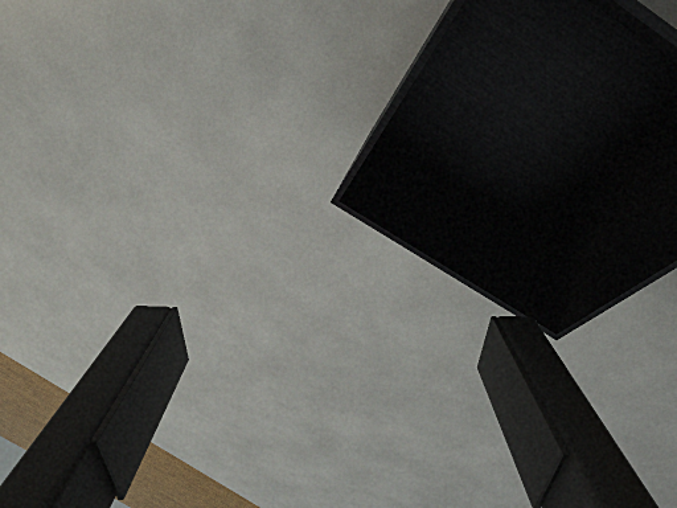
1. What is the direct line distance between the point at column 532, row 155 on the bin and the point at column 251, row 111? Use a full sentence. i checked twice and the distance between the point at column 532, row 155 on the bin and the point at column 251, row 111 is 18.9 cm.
Measured point to point, the point at column 532, row 155 on the bin and the point at column 251, row 111 are 18.9 cm apart.
